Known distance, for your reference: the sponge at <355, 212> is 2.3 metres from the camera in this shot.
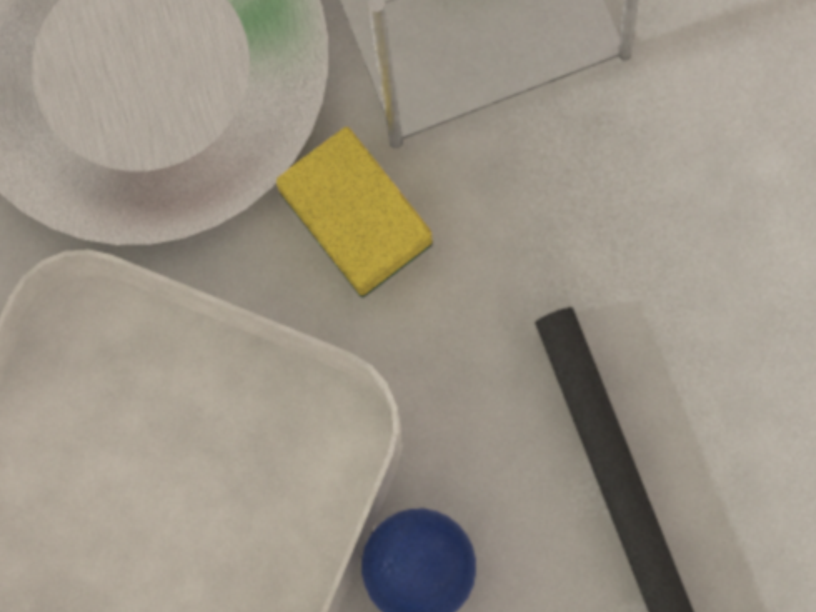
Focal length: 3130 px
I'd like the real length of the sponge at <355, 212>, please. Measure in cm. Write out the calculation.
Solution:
Depth ≈ 230.0 cm (as stated)
Edge pixels: (310, 153), (400, 269)
Size in pixels = √((400 - 310)² + (269 - 153)²) = 147 px
True size = depth · size in pixels / focal length = 230.0 · 147 / 3130 = 10.8 cm
